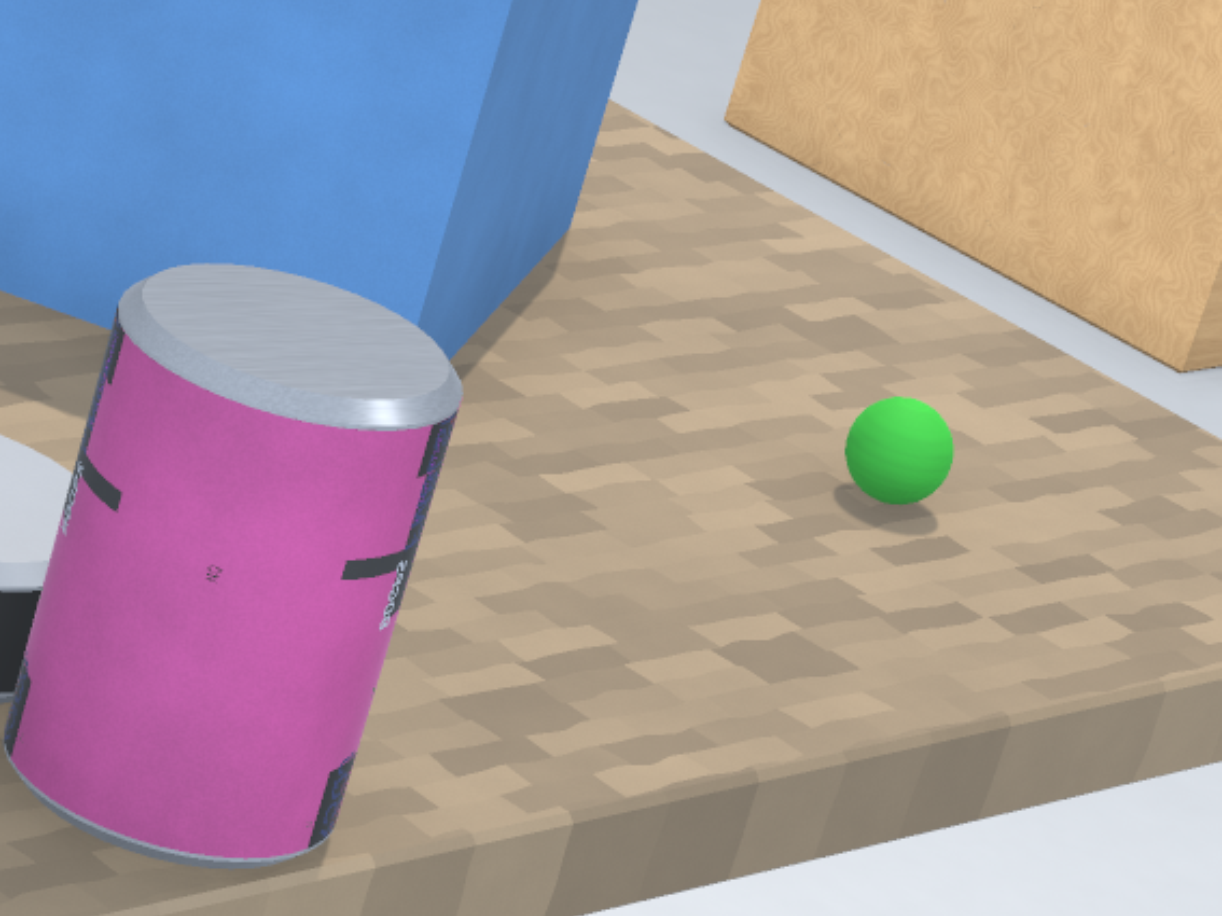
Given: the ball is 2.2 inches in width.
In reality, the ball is 2.2 inches wide.
